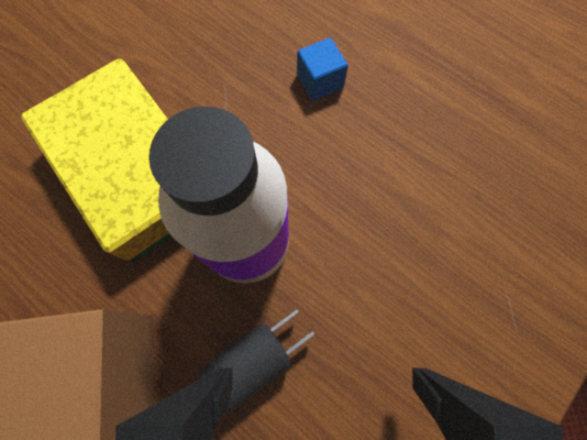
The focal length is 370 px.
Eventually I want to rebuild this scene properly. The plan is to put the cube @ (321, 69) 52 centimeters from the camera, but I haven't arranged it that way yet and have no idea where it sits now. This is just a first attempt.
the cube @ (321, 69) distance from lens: 21.5 centimeters
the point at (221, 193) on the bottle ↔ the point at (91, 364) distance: 8.9 centimeters
